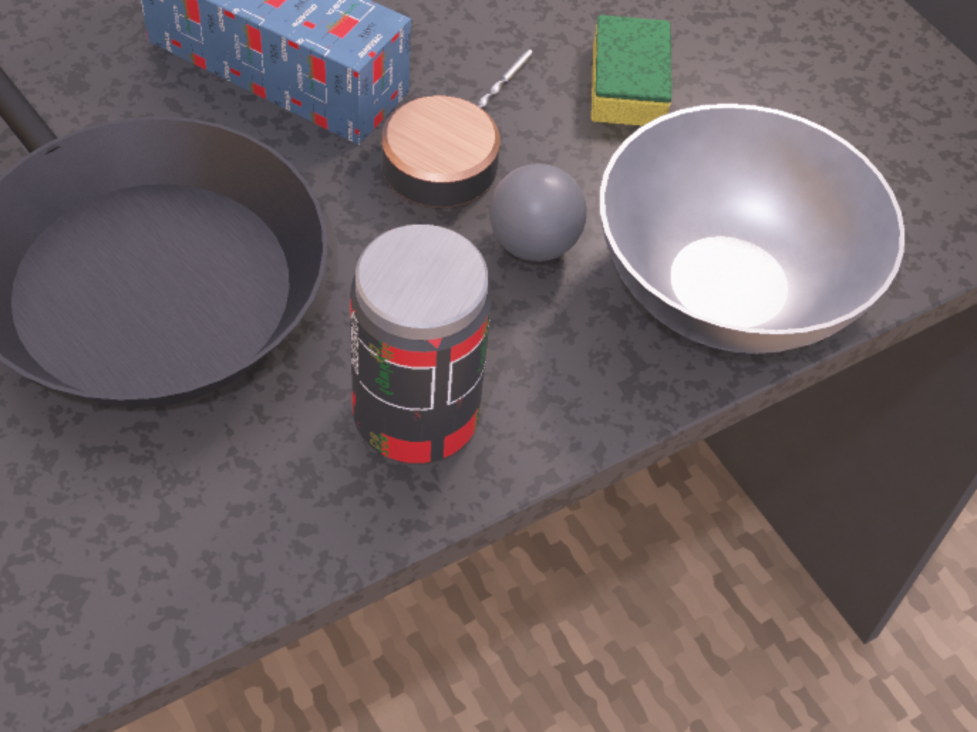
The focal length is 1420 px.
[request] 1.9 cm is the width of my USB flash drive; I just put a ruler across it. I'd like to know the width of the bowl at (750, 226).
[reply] Around 19.3 cm across.
